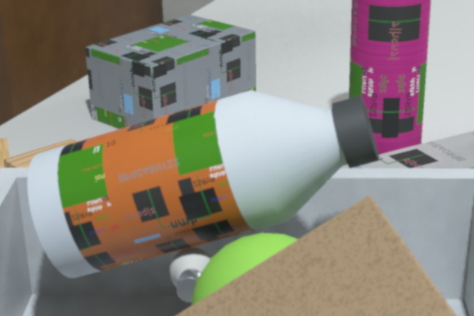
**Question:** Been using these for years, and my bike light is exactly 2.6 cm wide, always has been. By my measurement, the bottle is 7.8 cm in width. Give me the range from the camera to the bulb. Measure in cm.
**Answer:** 56.9 centimetres

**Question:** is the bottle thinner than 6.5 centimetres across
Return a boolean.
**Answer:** false

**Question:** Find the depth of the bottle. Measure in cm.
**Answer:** 54.7 centimetres

